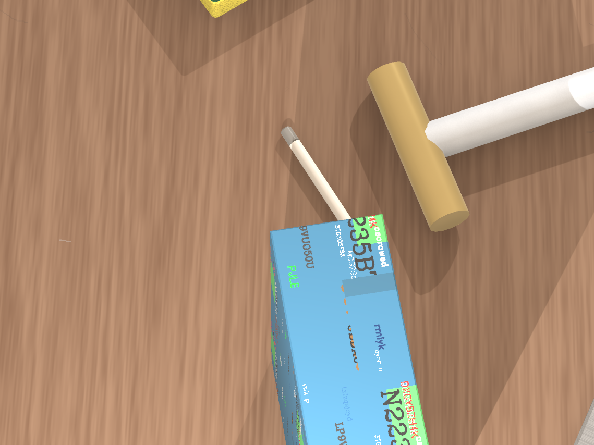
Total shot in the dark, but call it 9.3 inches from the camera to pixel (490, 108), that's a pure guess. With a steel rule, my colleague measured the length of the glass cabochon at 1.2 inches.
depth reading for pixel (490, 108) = 48.9 inches
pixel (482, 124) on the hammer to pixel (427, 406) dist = 7.2 inches
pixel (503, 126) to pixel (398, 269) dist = 4.5 inches
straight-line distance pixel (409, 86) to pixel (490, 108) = 2.1 inches
